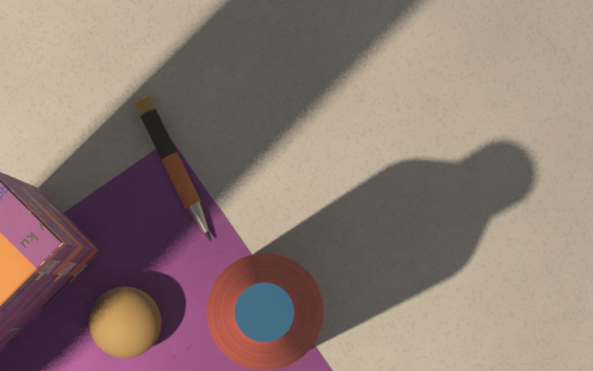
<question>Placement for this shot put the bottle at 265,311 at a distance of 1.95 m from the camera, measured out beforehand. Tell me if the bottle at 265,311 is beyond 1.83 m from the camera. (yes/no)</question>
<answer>yes</answer>
